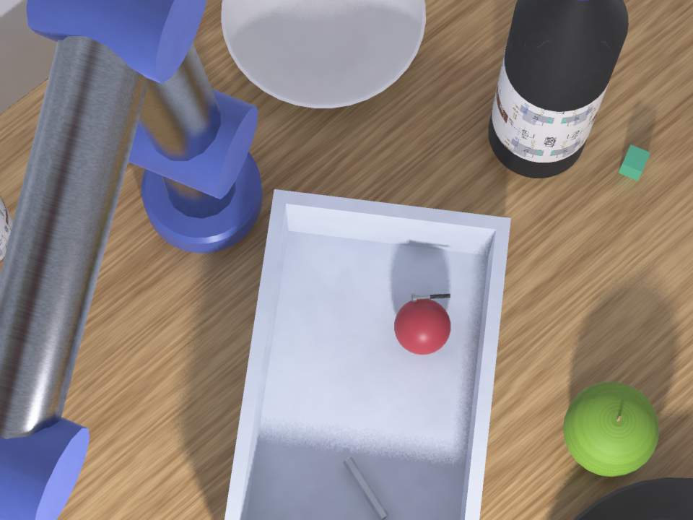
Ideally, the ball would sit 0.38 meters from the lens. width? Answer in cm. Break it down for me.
Depth ≈ 140.0 cm
Edges: (394, 329), (449, 325)
Span in the image = √((449 − 394)² + (329 − 325)²) = 55 px
Focal length ≈ 1660 px
True span = depth × span in the image / focal length = 140.0 × 55 / 1660 = 4.6 cm
